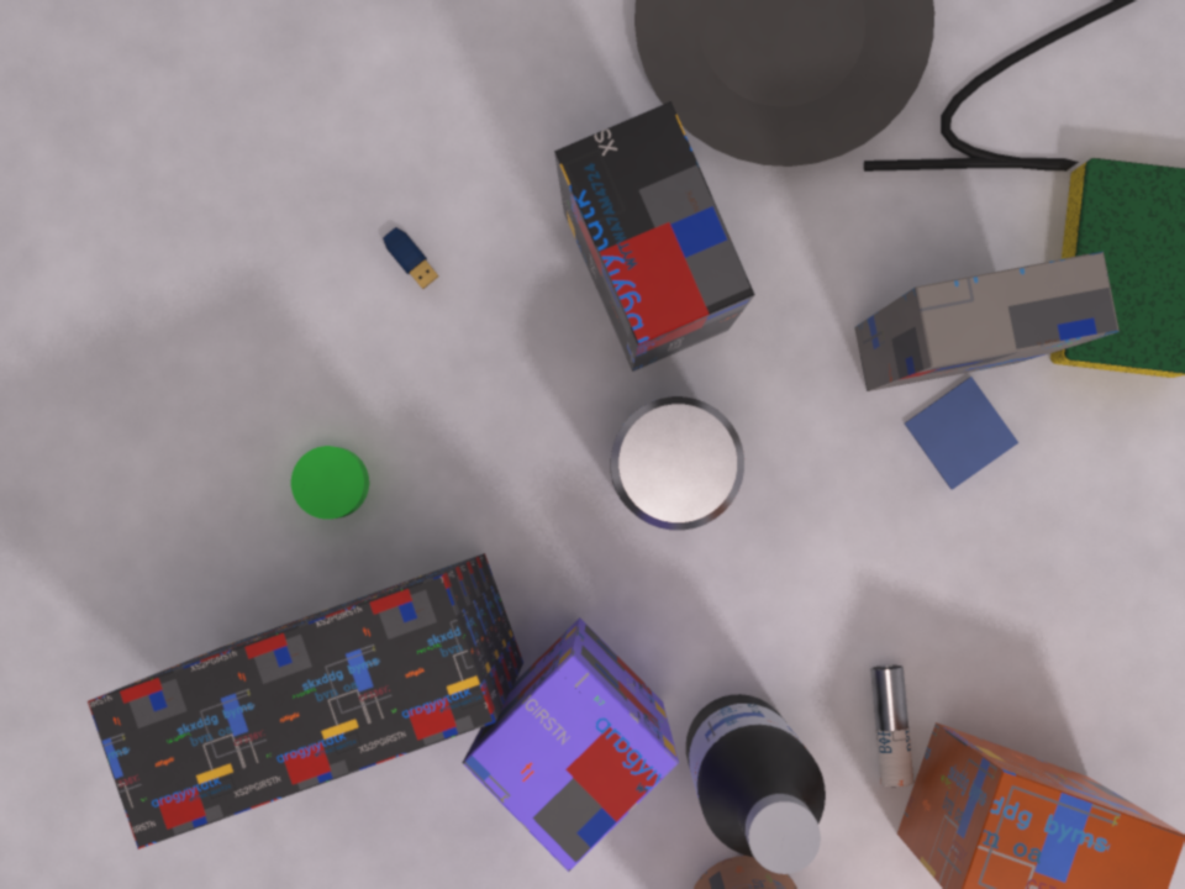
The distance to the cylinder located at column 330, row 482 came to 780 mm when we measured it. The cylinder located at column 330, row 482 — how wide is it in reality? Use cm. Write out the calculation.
Distance ≈ 78.0 cm, as given
Edge pixels: (291, 482), (368, 482)
Size in pixels = 368 - 291 = 77 px
Focal length ≈ 1580 px
Real size = distance * size in pixels / focal length = 78.0 * 77 / 1580 = 3.8 cm
